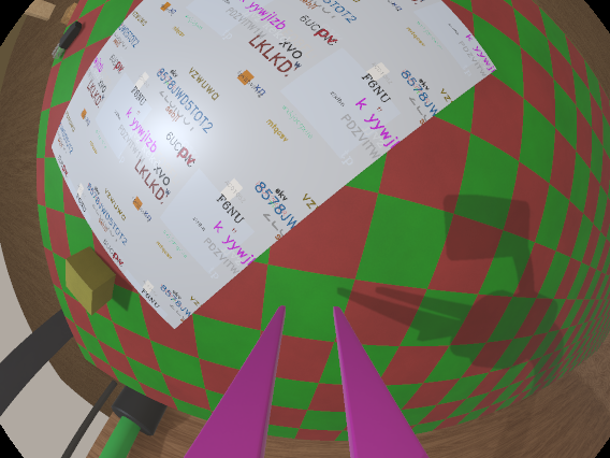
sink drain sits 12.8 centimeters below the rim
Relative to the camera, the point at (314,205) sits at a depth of 11.3 centimeters.
